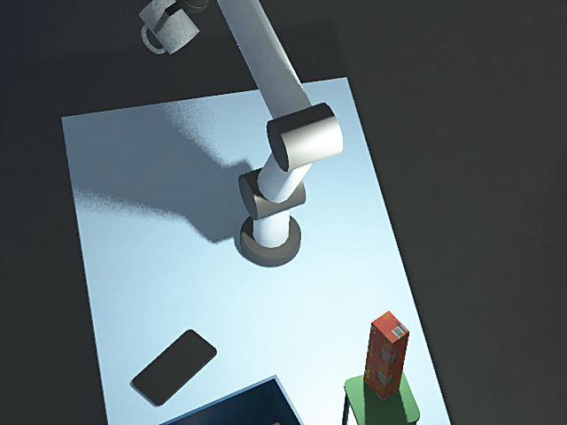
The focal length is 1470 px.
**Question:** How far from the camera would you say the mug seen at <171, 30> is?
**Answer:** 3.05 metres, roughly.

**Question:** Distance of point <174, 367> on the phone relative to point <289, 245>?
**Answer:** Roughly 0.34 metres.

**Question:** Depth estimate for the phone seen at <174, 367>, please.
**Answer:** Roughly 2.75 metres from the viewpoint.

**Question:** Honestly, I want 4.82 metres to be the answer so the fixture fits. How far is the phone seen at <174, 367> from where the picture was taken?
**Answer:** The phone seen at <174, 367> sits about 2.75 metres away.

